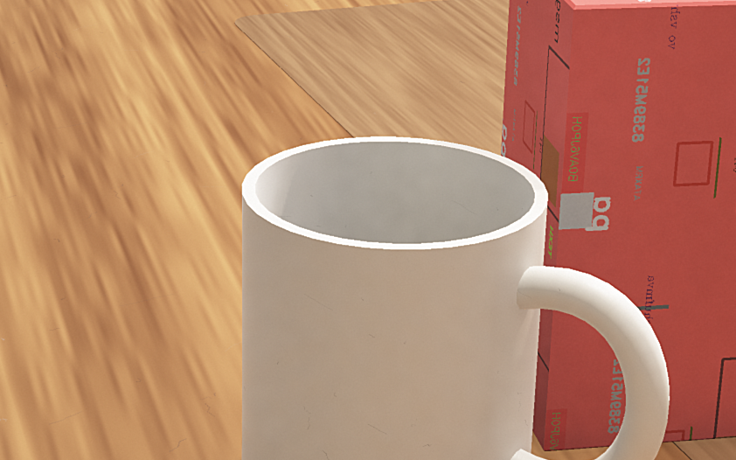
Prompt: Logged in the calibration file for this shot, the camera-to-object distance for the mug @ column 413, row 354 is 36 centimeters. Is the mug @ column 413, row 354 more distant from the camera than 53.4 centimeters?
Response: No.

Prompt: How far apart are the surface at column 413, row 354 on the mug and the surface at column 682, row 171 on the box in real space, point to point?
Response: I get 8.2 centimeters.

